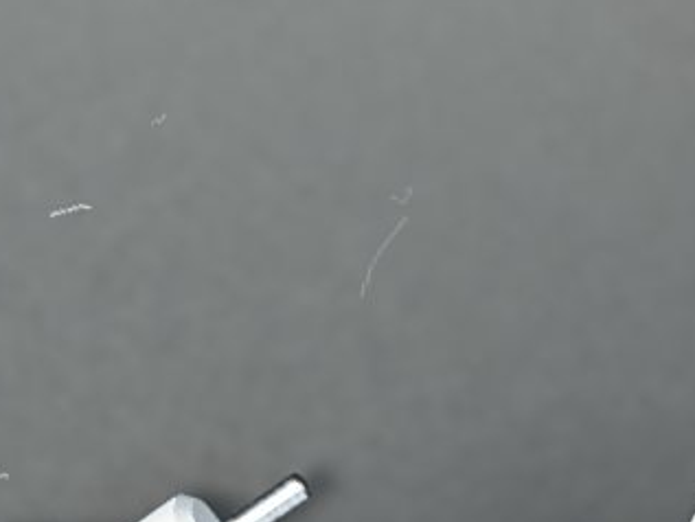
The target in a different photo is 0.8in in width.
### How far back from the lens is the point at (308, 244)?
About 5.2in.

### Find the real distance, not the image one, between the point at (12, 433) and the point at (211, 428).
roughly 1.3in

